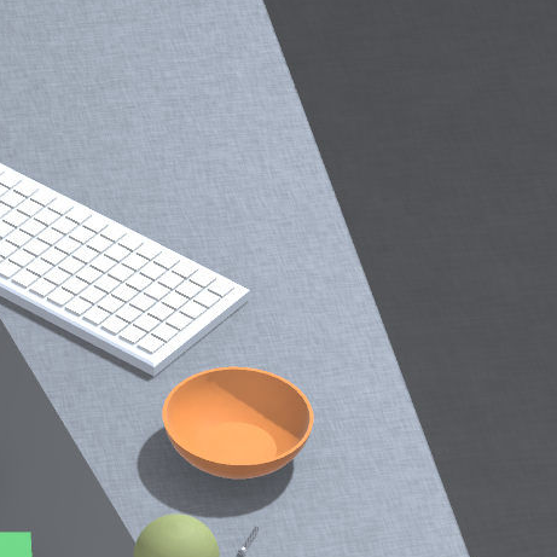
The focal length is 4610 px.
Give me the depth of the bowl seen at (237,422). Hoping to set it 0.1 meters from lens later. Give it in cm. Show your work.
Actual size ≈ 11.8 cm
Opposite edges: (164, 423), (312, 423)
Size in the image = 312 − 164 = 148 px
Distance = focal length × actual size ÷ size in the image = 4610 × 11.8 ÷ 148 = 367.6 cm
